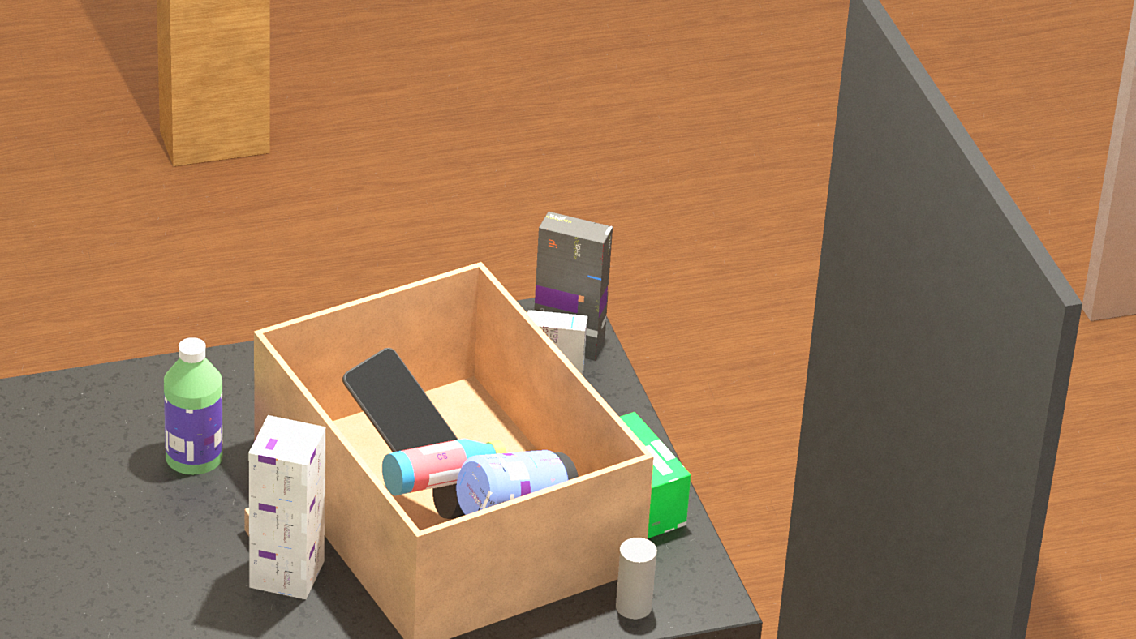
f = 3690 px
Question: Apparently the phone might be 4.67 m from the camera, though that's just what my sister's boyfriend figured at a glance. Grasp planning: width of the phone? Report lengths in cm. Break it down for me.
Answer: Distance ≈ 421.7 cm
Opposite edges: (373, 426), (423, 390)
Size in the image = sqrt((423 - 373)^2 + (426 - 390)^2) = 62 px
True size = distance * size in the image / focal length = 421.7 * 62 / 3690 = 7.1 cm
